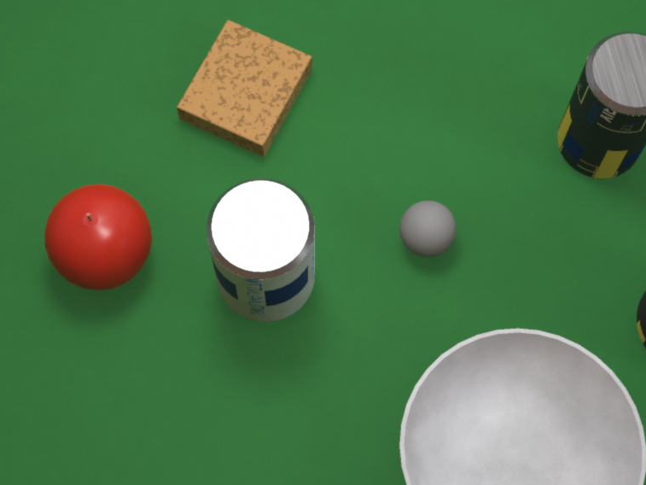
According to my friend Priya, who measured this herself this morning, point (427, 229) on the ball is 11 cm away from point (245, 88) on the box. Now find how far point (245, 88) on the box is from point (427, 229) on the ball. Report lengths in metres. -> 0.11 m
